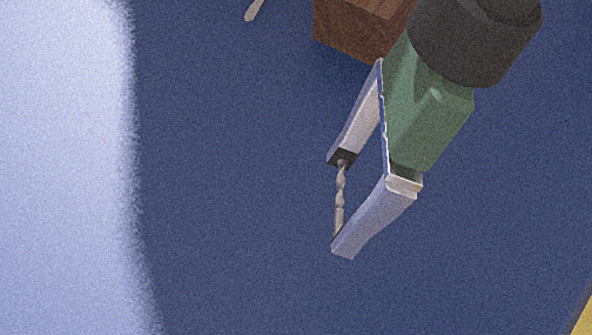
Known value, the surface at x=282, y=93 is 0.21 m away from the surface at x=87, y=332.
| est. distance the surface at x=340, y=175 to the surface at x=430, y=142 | 0.11 m |
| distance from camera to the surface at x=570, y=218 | 1.64 m |
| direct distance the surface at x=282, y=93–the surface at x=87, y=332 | 0.21 m |
